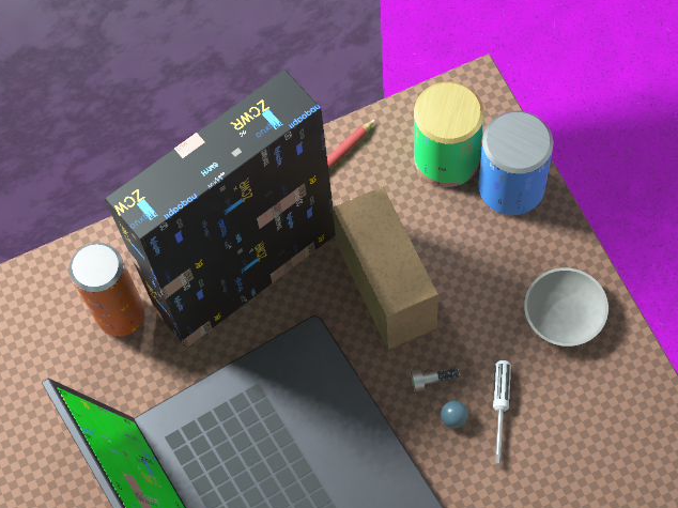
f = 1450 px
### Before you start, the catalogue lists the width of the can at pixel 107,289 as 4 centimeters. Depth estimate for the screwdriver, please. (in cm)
121 centimeters.

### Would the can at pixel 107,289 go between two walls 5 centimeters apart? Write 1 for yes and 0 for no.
1

